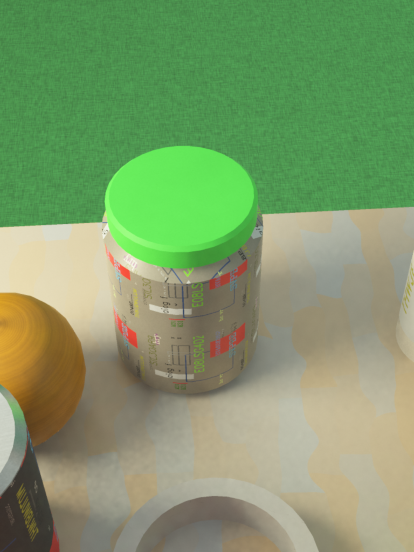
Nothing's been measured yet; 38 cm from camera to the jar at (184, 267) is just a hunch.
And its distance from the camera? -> Approximately 43 cm.
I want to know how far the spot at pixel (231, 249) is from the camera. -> Approximately 43.4 cm.
